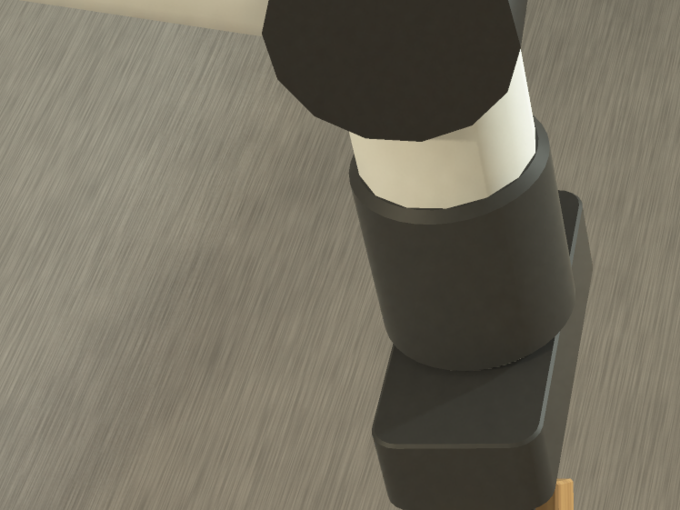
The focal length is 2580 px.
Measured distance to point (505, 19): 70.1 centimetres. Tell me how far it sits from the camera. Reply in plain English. In camera coordinates, point (505, 19) has a depth of 70.1 centimetres.
